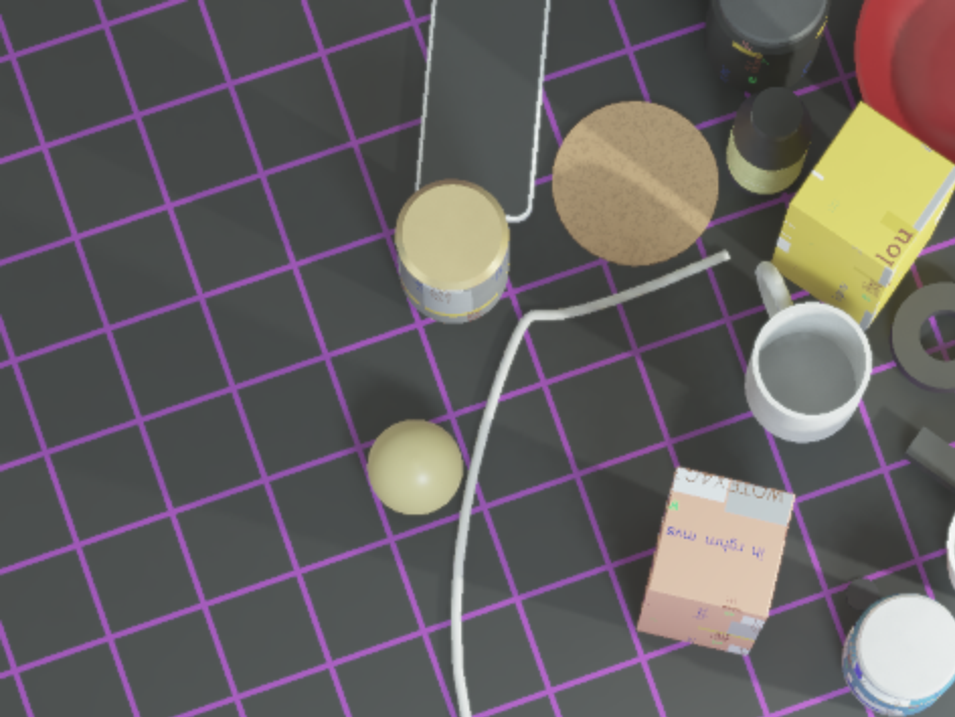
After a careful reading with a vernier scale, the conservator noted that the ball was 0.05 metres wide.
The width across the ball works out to 0.05 metres.
